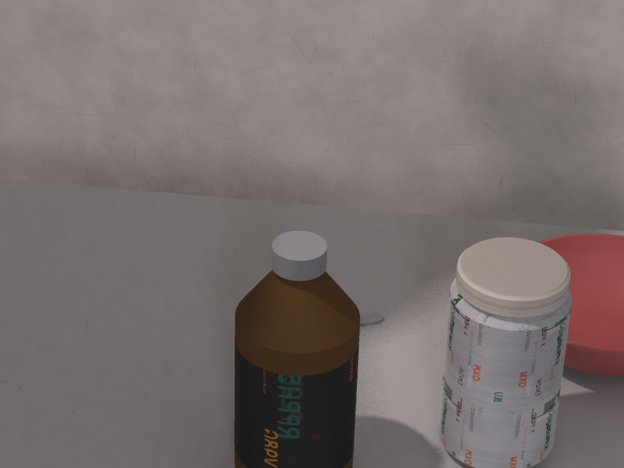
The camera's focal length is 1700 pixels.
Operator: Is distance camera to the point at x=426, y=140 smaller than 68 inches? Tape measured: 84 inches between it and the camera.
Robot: Nope
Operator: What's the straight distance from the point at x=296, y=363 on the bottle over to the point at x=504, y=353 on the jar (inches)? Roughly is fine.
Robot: 6
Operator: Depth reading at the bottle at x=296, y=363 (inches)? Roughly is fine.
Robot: 50
